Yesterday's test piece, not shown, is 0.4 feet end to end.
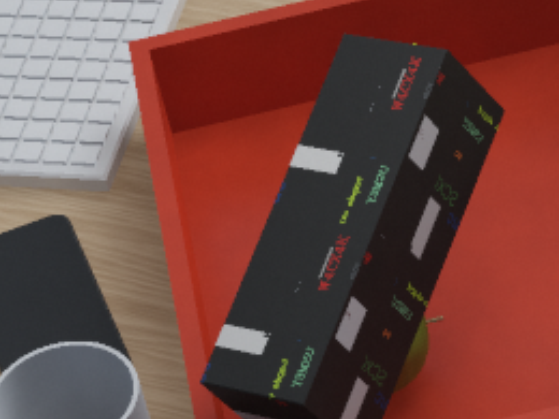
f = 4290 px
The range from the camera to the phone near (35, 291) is 8.6 feet.
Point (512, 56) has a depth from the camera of 8.8 feet.
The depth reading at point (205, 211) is 8.7 feet.
